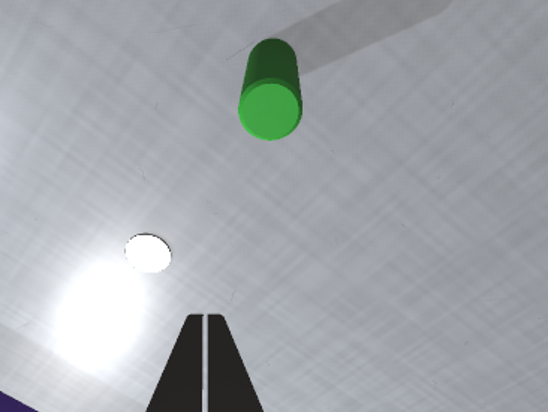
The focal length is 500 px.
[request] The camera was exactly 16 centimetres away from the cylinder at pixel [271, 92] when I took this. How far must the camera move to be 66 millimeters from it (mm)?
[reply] That comes to 94 millimeters.
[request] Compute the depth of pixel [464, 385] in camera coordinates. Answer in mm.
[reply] The depth is 313 millimeters.
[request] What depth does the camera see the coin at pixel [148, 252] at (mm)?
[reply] 264 millimeters.
